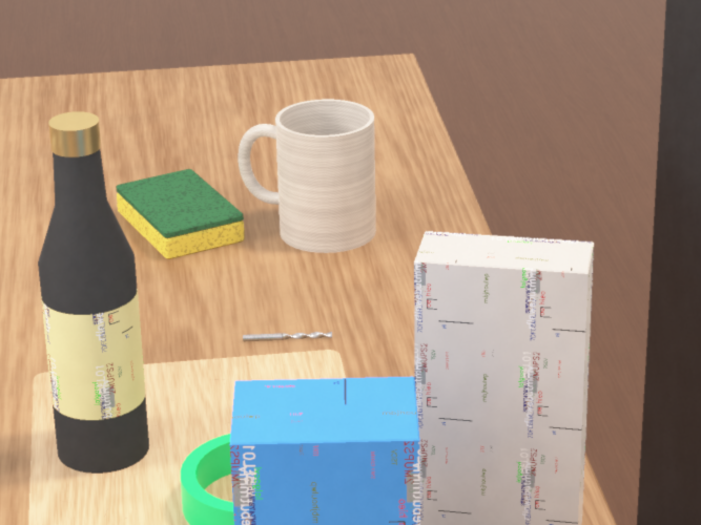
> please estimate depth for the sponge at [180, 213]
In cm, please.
About 153.7 centimeters.
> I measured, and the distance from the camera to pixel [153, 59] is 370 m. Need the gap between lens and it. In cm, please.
About 368 centimeters, going by the photo. Is 370 m a typo?
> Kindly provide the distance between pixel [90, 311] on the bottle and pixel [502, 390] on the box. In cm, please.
About 26.3 centimeters.
